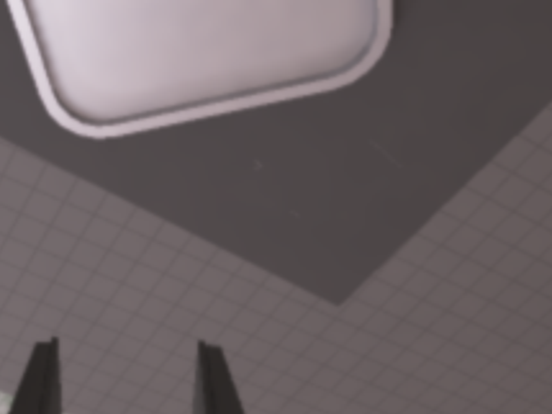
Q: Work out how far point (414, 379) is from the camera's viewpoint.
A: 51.9 centimeters
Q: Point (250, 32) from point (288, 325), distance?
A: 20.5 centimeters
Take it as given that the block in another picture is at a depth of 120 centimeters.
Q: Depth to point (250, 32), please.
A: 34.7 centimeters
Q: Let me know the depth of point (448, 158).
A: 41.4 centimeters
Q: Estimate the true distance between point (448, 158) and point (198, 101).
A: 14.3 centimeters
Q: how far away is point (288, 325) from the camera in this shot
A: 47.1 centimeters
